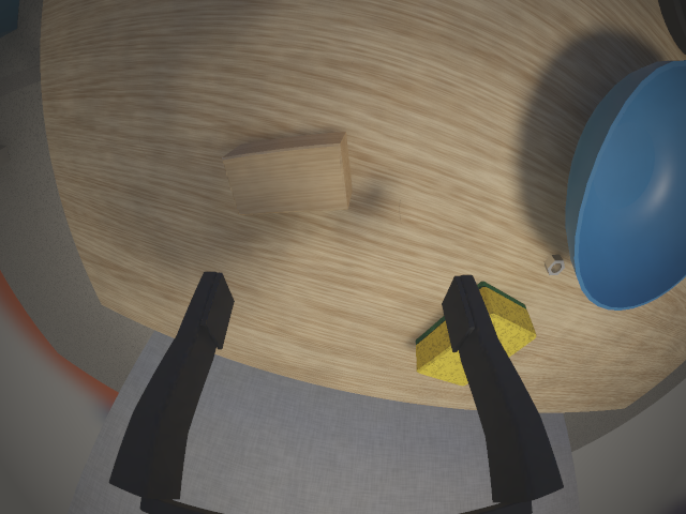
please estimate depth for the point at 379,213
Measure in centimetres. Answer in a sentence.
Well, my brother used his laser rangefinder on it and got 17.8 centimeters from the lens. It's 17.8 centimeters away.
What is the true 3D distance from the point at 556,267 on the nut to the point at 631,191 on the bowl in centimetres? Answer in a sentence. It comes to 8.5 centimeters.
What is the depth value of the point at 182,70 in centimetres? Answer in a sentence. The camera is 13 centimeters from the point at 182,70.
